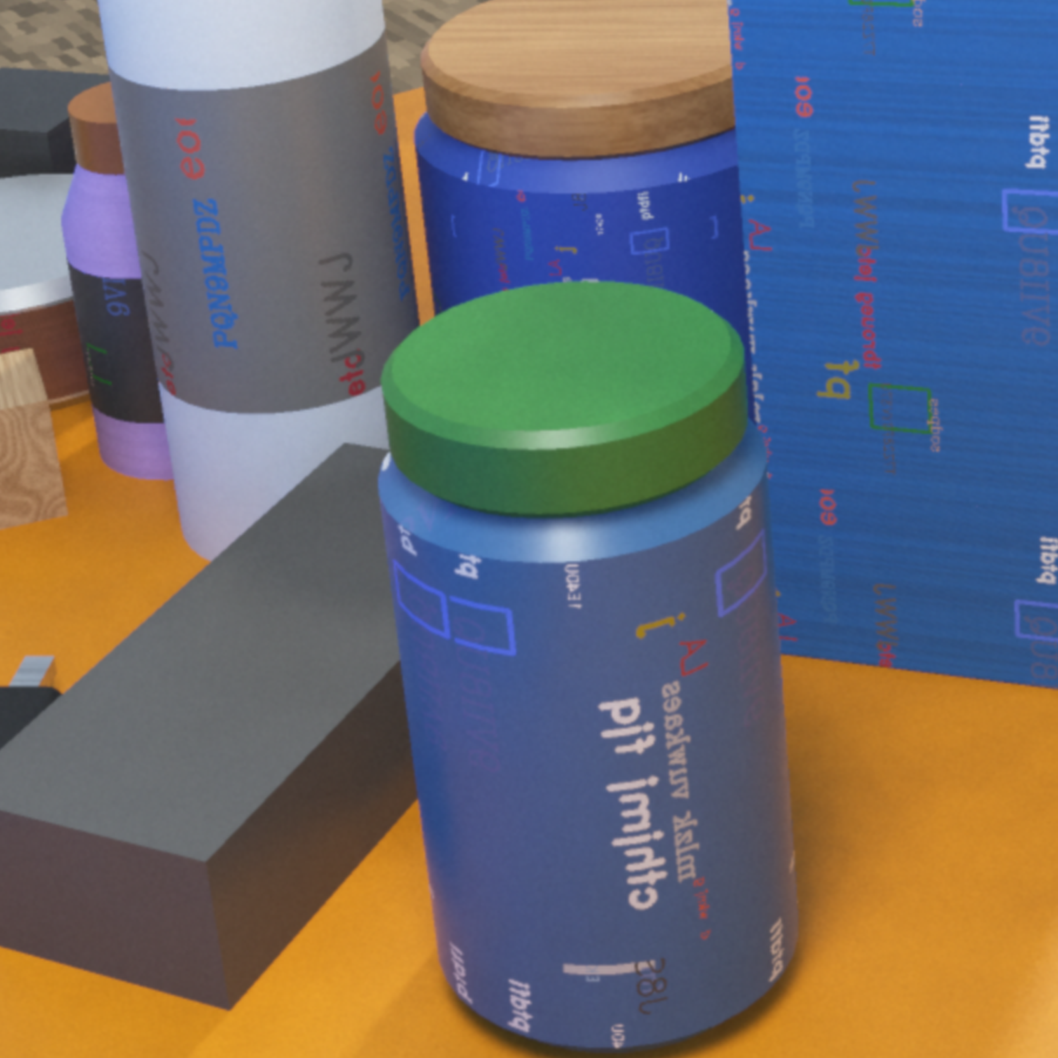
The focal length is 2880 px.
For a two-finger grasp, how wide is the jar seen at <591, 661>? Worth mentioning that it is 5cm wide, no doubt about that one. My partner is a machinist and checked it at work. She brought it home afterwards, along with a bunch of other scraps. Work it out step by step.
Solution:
Real size ~ 5.0 cm (from the question)
No estimate is needed, so the answer is 5.0 cm.
